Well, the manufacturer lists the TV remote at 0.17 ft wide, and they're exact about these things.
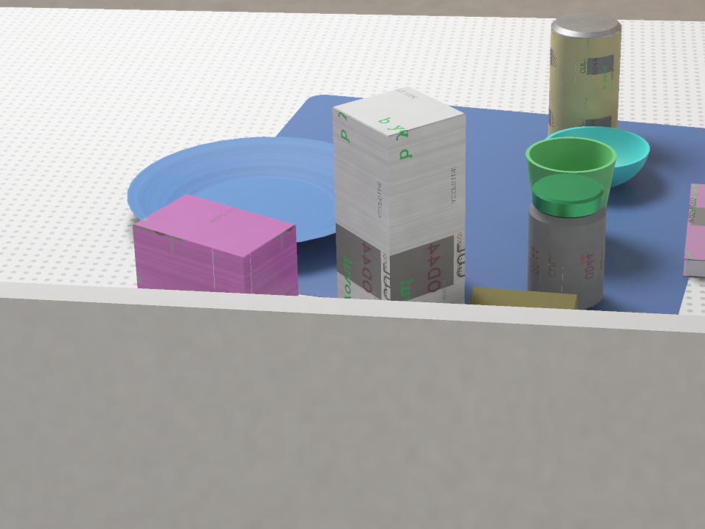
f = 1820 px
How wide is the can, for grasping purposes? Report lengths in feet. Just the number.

0.2

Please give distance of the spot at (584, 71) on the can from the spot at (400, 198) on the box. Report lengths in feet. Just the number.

1.4

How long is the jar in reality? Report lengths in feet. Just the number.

0.3

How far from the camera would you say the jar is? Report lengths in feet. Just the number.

4.6

